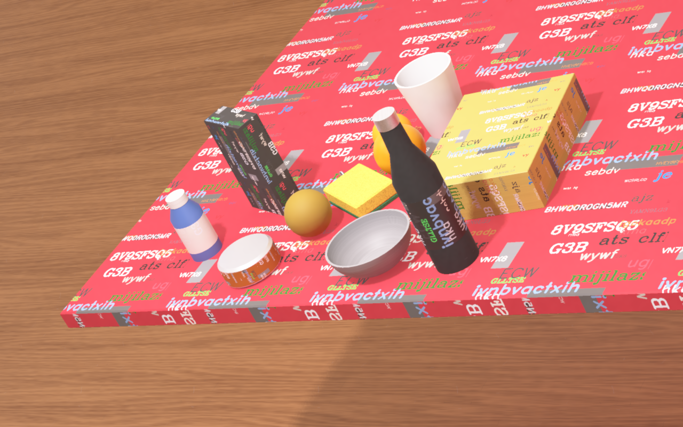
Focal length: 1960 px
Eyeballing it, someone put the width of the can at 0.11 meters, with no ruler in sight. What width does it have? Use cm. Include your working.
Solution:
Depth ≈ 268.8 cm
Edge pixels: (222, 275), (275, 245)
Apparent size = √((275 - 222)² + (275 - 245)²) = 61 px
Real size = depth · apparent size / focal length = 268.8 · 61 / 1960 = 8.4 cm
